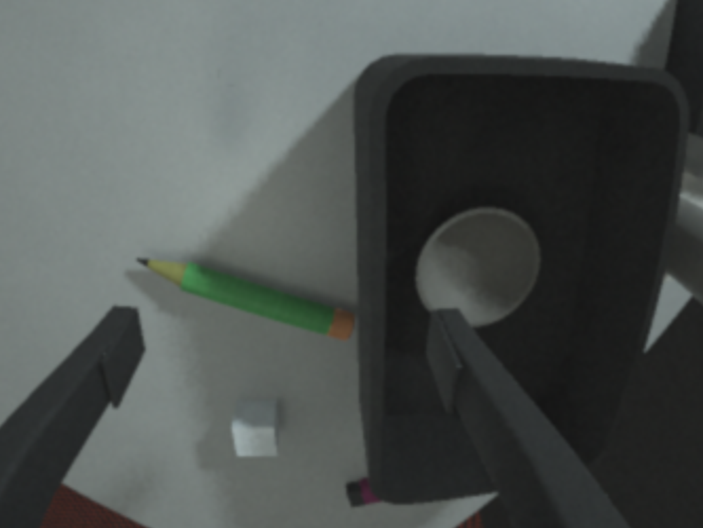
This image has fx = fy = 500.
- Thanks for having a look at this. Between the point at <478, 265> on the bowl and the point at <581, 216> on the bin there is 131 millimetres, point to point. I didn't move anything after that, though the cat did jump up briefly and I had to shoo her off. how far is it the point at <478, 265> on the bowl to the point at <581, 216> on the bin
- Measured in 3D, the distance from the point at <478, 265> on the bowl to the point at <581, 216> on the bin is 131 millimetres.
